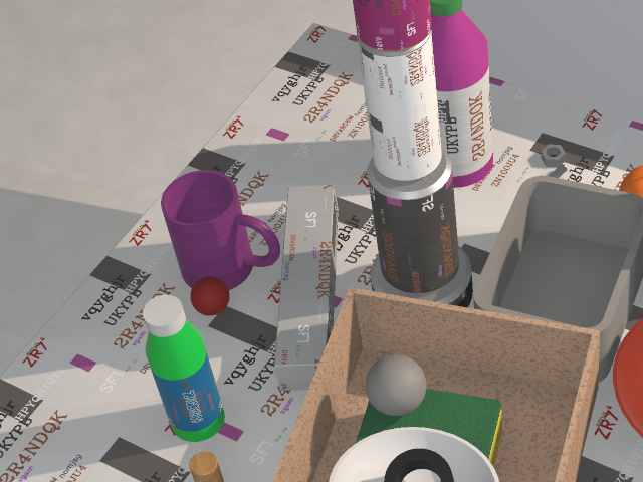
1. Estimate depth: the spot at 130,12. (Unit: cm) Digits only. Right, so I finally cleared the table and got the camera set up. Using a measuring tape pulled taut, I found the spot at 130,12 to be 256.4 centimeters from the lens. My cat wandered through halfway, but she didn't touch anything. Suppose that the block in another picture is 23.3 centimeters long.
256.4
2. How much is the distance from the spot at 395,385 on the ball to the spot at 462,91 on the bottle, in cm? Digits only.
29
